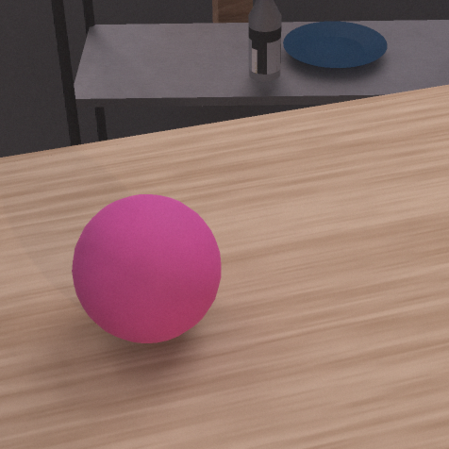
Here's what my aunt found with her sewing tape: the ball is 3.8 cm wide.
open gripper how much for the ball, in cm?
3.8 cm wide.
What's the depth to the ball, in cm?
It's 24.1 cm away.
